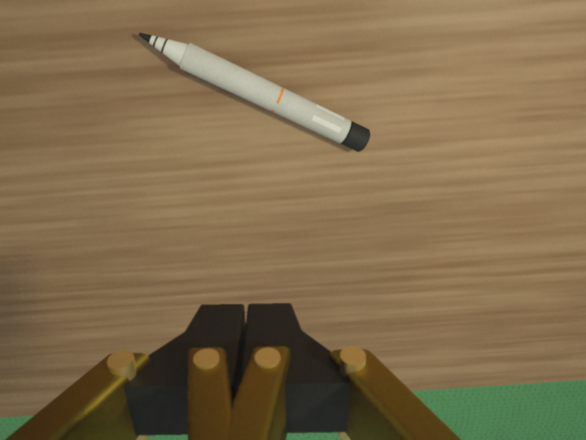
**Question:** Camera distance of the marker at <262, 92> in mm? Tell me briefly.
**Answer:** Around 212 mm.

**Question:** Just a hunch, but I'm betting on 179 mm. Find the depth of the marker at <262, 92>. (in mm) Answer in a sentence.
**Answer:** I'd estimate 212 mm.

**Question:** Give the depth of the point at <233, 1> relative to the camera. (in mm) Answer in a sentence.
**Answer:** I'd say 204 mm.

